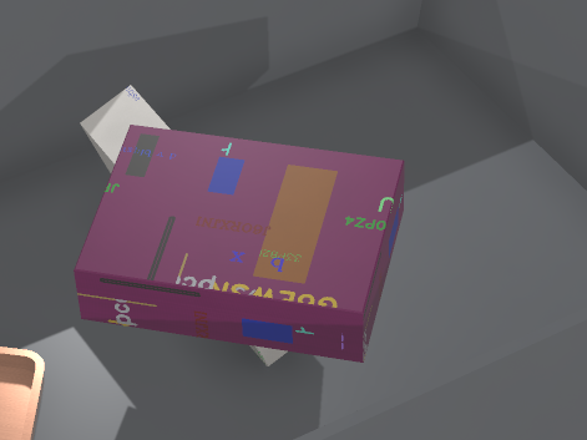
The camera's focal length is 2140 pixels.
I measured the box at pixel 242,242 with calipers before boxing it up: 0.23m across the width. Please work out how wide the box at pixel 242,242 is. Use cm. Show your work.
Real span ≈ 23.0 cm (your figure)
No estimate is needed, so the answer is 23.0 cm.
